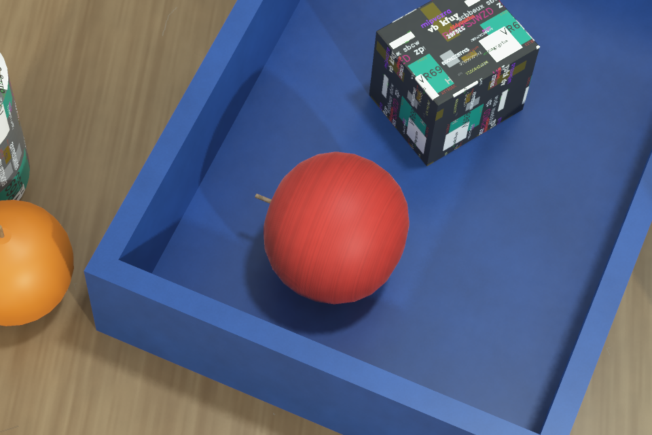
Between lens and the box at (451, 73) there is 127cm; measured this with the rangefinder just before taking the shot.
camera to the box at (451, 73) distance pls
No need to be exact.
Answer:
The camera is 127cm from the box at (451, 73).
